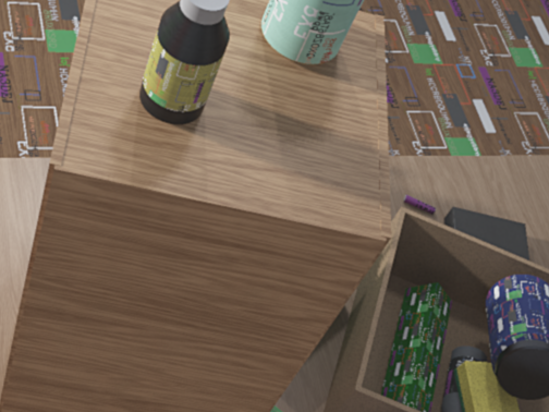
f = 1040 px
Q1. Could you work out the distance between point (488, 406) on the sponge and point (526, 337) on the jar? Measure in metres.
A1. 0.094 m.

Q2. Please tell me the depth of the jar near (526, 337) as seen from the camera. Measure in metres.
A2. 1.129 m.

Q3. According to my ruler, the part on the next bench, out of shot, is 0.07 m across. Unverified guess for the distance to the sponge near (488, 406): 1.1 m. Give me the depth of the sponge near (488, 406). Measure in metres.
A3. 1.163 m.

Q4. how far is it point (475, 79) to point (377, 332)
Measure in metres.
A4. 1.674 m.

